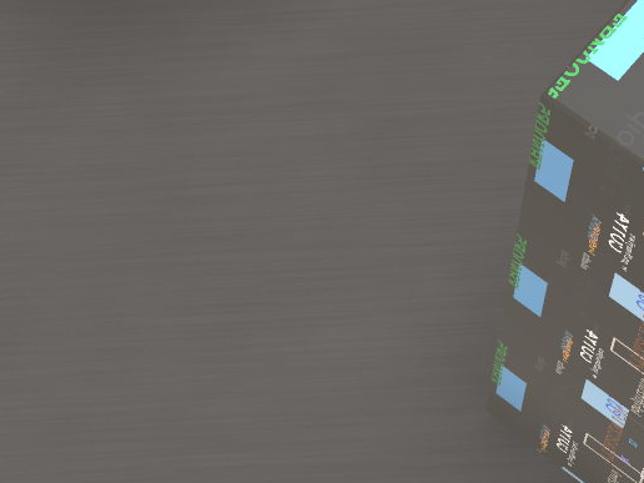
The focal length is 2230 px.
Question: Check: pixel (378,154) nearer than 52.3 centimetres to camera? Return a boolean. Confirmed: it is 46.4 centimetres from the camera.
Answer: True

